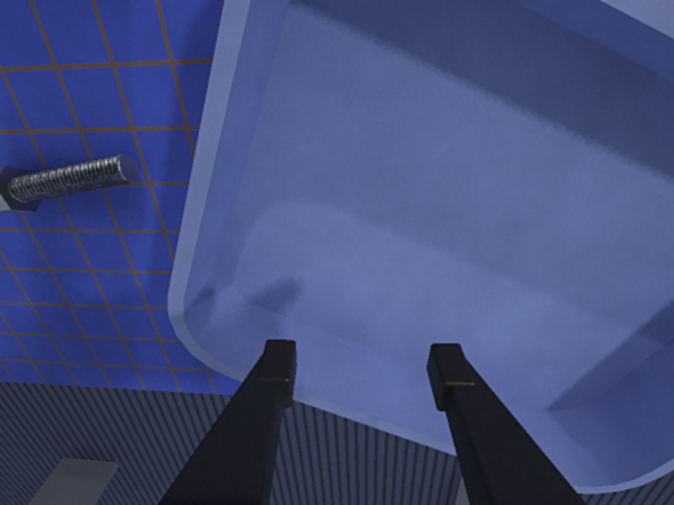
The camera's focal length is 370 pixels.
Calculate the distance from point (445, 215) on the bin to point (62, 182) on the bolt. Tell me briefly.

Around 21 centimeters, point to point.

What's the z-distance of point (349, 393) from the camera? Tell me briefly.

About 22.3 centimeters.

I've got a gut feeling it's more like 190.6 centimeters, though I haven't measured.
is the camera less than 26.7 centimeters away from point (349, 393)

yes

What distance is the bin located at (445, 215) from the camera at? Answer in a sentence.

That's 20.5 centimeters.

